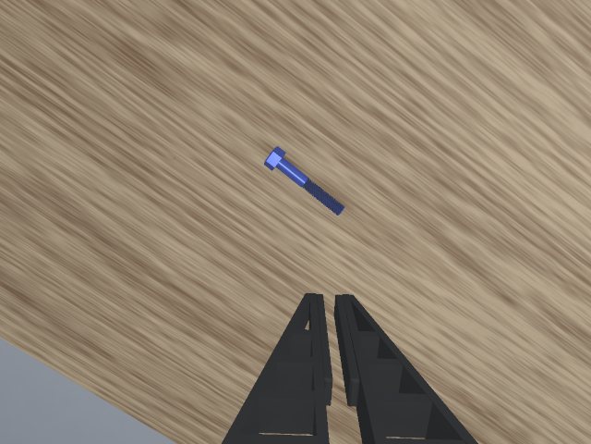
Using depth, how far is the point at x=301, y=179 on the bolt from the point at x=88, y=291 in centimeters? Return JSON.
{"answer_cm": 17.8}

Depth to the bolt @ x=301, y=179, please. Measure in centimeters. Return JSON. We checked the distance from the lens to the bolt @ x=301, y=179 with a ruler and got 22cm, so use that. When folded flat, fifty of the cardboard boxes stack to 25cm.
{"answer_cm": 22}

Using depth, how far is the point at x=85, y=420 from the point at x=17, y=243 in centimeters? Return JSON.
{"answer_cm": 117}

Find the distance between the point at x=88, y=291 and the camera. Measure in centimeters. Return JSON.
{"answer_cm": 26.1}

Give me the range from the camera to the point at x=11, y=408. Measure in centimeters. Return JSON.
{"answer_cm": 113.1}

